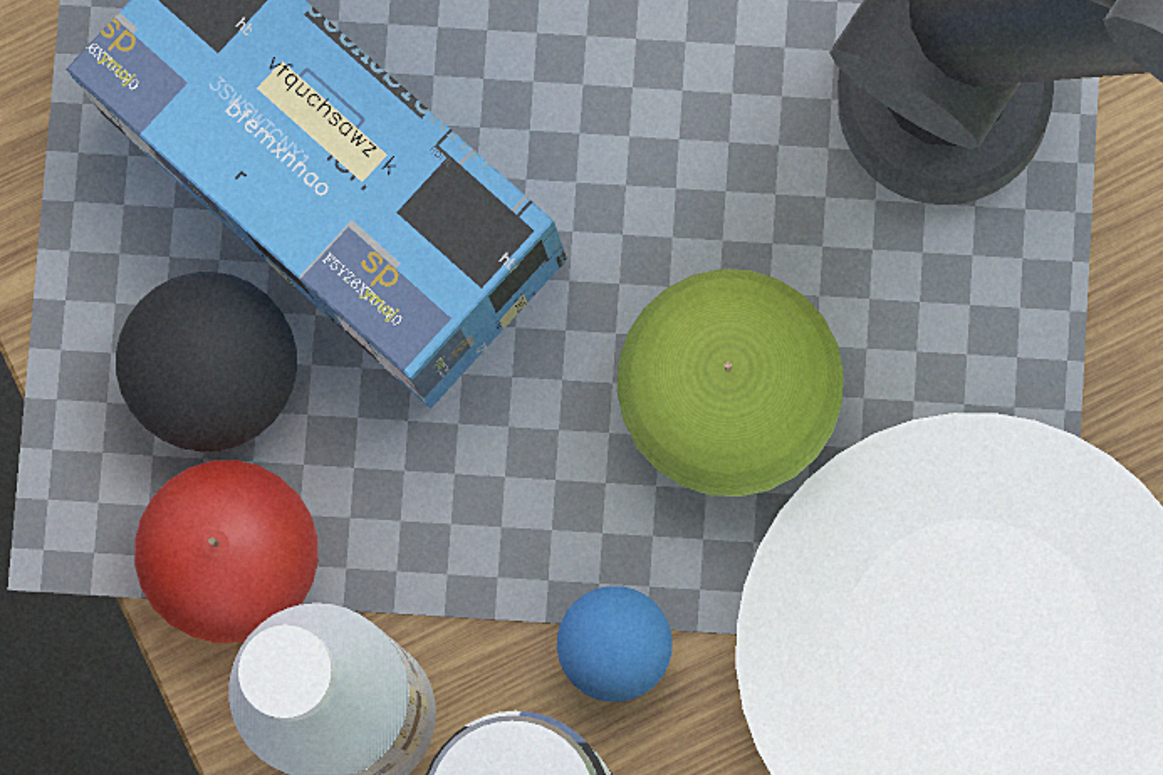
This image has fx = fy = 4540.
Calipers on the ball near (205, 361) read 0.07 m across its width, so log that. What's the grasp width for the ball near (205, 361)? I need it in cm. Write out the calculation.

Real size = 7.0 cm (as stated)
There's nothing to calculate: the width is 7.0 cm.
